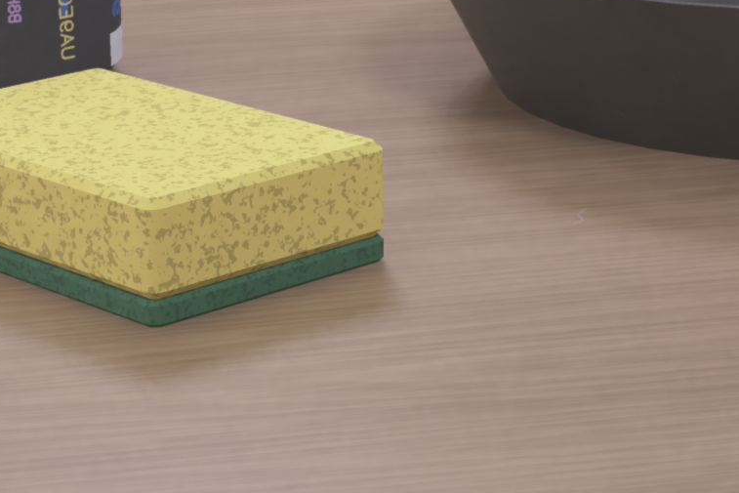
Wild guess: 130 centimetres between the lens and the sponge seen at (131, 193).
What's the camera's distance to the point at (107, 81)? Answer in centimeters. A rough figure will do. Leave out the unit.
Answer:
65
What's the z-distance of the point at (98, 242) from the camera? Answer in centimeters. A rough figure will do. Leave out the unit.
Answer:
56
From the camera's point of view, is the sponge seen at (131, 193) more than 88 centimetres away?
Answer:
No
